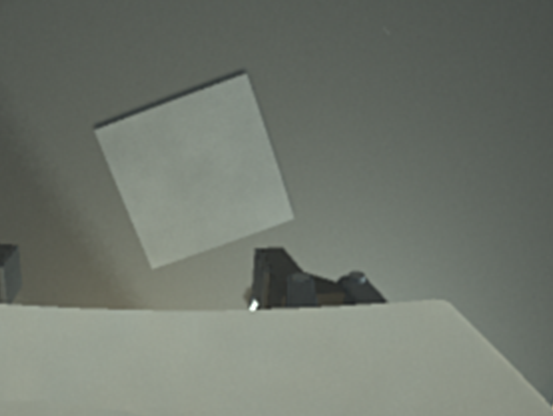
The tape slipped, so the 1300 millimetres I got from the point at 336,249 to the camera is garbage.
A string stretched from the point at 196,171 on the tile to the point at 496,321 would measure 259 millimetres.
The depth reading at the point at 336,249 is 322 millimetres.
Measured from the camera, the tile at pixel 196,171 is 285 millimetres away.
